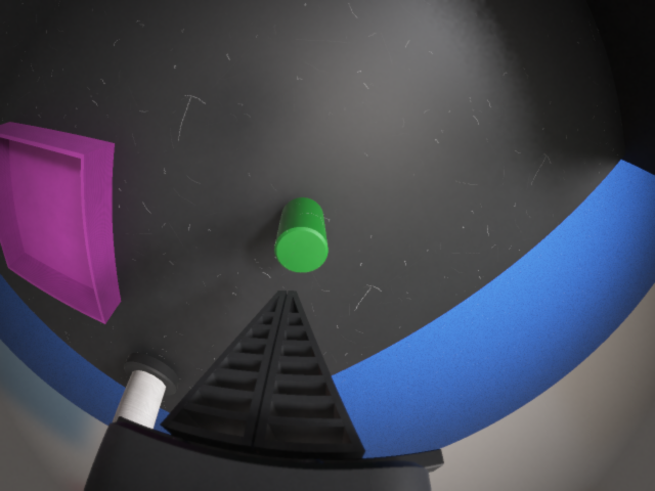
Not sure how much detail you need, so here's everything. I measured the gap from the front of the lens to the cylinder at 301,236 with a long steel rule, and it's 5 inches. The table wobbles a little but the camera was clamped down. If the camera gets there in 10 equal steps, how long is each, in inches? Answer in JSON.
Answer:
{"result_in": 0.5}
